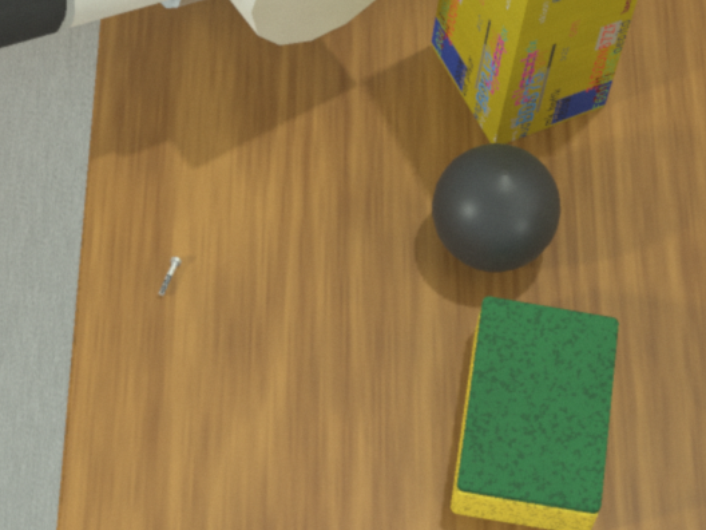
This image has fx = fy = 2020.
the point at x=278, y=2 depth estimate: 39.4 inches
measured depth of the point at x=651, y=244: 42.4 inches
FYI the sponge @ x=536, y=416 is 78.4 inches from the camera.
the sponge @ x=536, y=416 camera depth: 78.4 inches
